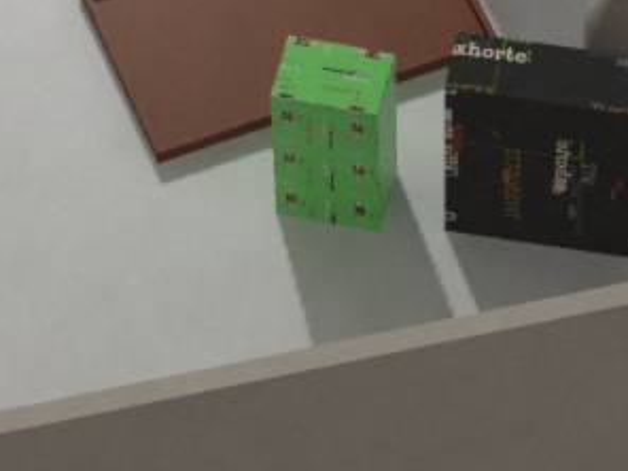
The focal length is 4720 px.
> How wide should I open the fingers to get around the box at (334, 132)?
0.1 metres
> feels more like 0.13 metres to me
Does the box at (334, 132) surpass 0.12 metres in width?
No
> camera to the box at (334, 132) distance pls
3.79 metres
